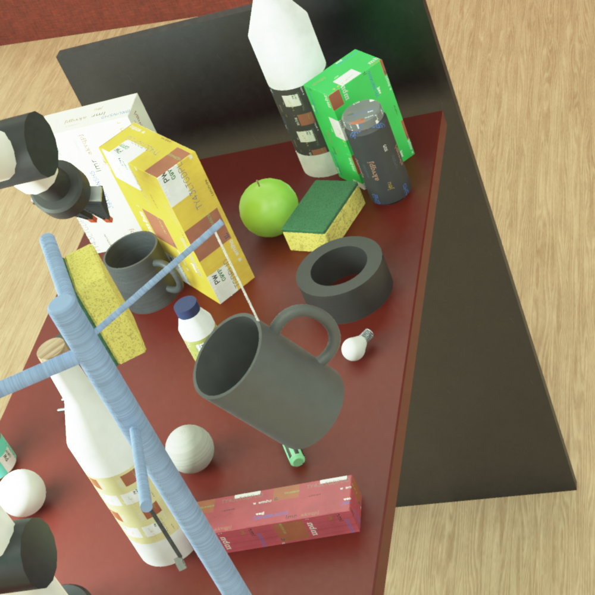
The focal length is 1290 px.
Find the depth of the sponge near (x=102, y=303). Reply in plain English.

104.4 centimetres, roughly.

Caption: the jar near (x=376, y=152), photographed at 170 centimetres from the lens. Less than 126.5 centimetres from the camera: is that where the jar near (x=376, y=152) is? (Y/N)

N.

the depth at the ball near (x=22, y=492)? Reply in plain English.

149.8 centimetres from the camera.

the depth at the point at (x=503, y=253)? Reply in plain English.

That's 212.7 centimetres.

